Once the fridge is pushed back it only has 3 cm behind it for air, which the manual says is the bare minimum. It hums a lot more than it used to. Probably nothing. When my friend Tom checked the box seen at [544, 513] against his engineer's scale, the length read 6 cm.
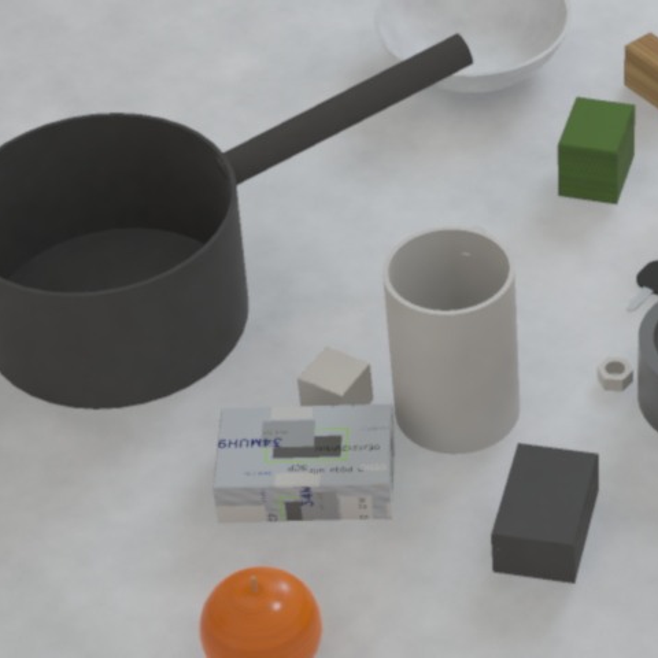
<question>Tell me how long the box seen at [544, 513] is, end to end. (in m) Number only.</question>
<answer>0.06</answer>
